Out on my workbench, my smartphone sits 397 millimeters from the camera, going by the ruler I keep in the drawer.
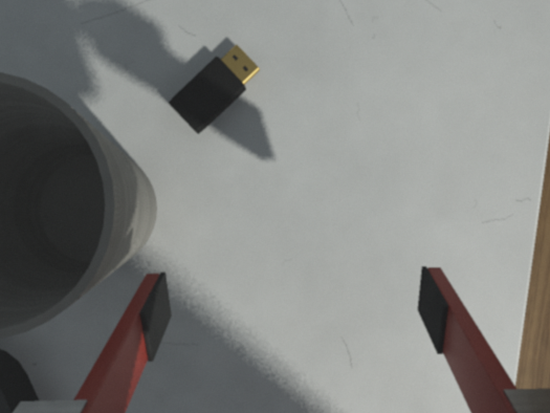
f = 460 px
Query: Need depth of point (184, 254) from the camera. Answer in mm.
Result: 231 millimeters.
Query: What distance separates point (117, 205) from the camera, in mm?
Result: 150 millimeters.
